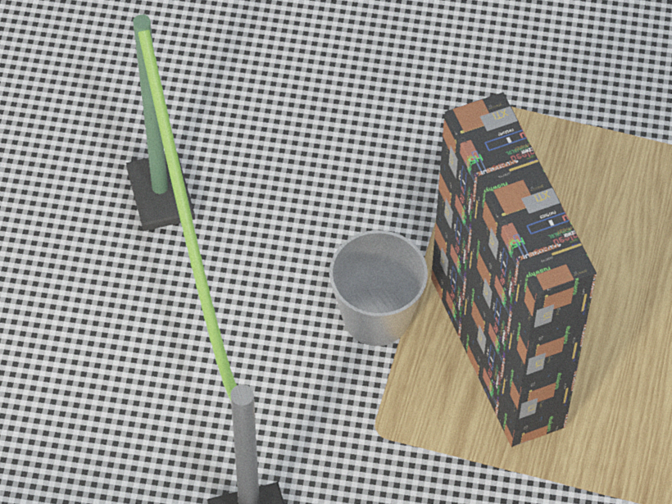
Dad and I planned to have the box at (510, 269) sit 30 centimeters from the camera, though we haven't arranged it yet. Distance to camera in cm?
209
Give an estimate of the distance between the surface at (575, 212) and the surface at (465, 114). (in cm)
34
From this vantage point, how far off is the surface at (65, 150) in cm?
245
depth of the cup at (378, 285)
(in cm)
237
